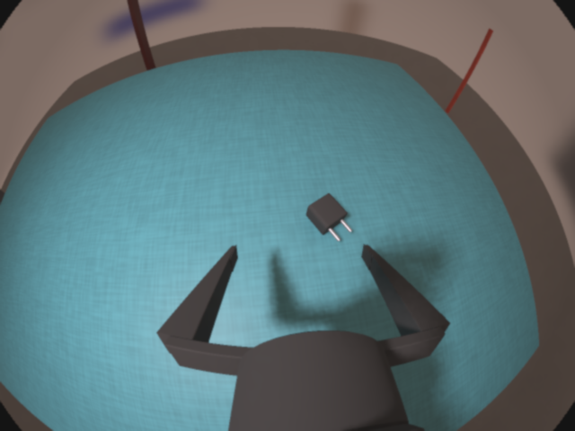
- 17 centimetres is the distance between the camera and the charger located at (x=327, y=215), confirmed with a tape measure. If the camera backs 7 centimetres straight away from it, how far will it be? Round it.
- 24 centimetres
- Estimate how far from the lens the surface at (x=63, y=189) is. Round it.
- Approx. 19 centimetres
